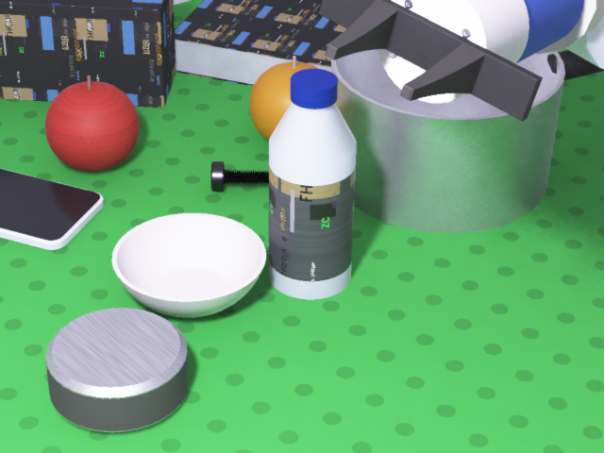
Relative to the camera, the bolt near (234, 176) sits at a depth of 42.3 inches.
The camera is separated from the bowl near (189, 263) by 39.2 inches.
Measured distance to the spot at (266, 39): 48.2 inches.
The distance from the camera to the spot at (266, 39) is 48.2 inches.
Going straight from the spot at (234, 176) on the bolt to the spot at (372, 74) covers 5.7 inches.
